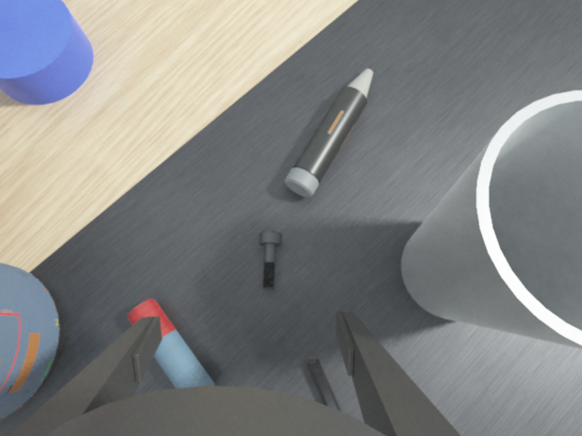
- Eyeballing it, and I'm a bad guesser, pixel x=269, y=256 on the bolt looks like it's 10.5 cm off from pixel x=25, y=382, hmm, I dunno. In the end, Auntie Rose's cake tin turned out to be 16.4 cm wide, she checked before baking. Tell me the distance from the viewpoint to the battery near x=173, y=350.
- ~17.8 cm
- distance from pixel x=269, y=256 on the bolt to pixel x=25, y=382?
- ~11.7 cm
